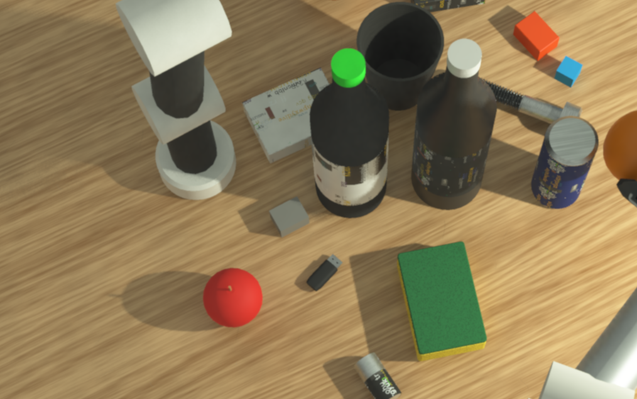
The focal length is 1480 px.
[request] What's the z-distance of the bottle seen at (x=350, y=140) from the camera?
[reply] Measured from the camera, the bottle seen at (x=350, y=140) is 1.38 metres away.
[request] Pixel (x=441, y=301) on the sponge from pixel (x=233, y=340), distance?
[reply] Taking depth into account, pixel (x=441, y=301) on the sponge and pixel (x=233, y=340) are 0.22 metres apart.
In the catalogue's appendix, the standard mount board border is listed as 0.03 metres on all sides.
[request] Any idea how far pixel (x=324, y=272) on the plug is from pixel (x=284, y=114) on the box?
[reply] The segment joining pixel (x=324, y=272) on the plug and pixel (x=284, y=114) on the box has a length of 0.18 metres.
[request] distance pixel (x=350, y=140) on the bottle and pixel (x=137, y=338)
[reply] Taking depth into account, pixel (x=350, y=140) on the bottle and pixel (x=137, y=338) are 0.33 metres apart.
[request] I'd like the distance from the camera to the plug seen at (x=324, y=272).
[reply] In camera coordinates, the plug seen at (x=324, y=272) has a depth of 1.54 metres.
